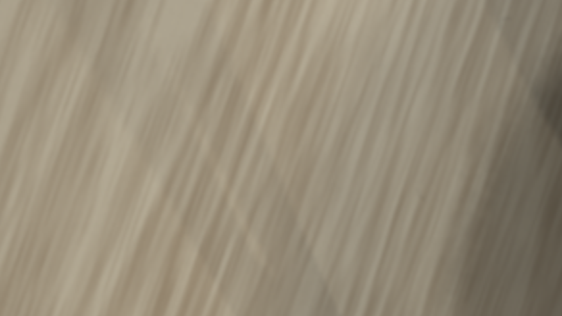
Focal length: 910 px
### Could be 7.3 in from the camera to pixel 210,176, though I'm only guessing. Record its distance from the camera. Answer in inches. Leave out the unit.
6.3

